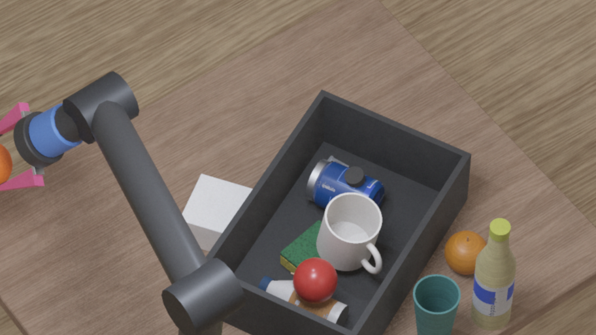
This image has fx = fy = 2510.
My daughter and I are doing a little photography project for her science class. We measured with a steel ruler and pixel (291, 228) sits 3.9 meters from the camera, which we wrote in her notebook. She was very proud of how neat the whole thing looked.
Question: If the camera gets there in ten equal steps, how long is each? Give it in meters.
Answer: 0.39 meters.

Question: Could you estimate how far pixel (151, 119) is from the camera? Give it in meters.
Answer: 4.03 meters.

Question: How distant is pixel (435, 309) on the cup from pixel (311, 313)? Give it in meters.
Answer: 0.22 meters.

